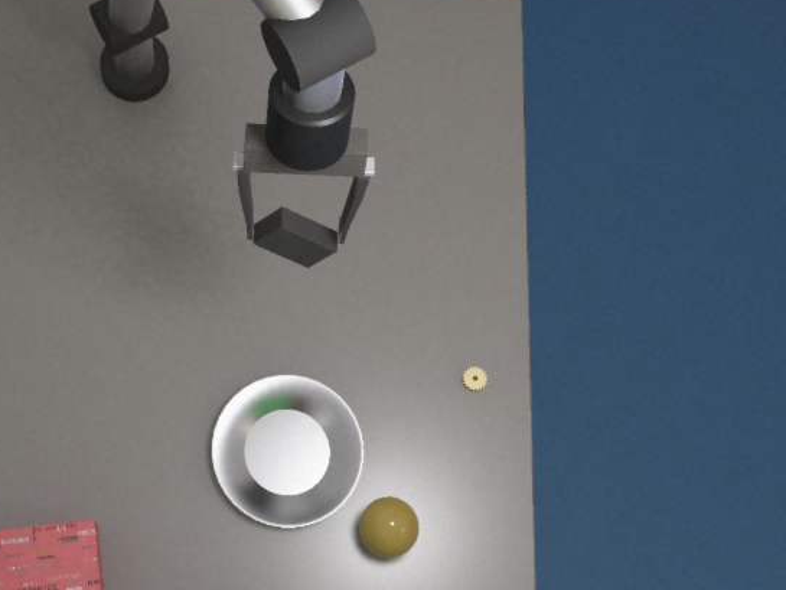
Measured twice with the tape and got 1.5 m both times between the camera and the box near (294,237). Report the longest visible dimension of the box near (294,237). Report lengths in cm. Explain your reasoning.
Distance from the camera ~ 150.0 cm (as stated)
Opposite edges: (259, 221), (331, 253)
Apparent size = sqrt((331 - 259)**2 + (253 - 221)**2) = 79 px
Focal length ~ 1590 px
Physical size = distance from the camera * apparent size / focal length = 150.0 * 79 / 1590 = 7.5 cm
